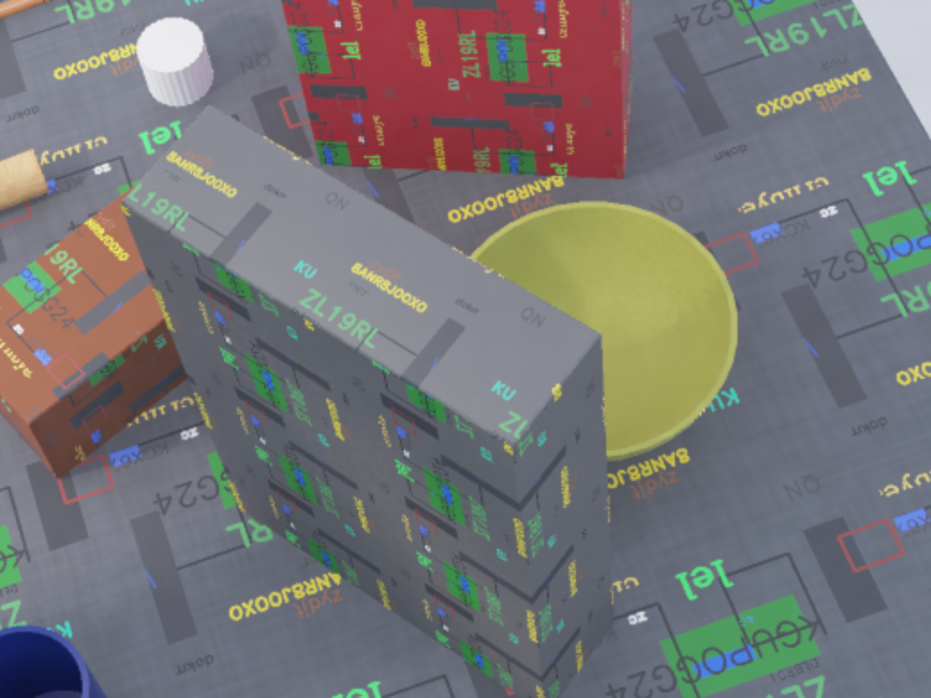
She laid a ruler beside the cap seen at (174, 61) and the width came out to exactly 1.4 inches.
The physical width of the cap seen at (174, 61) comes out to 1.4 inches.
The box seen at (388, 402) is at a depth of 33.2 inches.
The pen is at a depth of 50.1 inches.
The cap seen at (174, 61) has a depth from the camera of 47.6 inches.
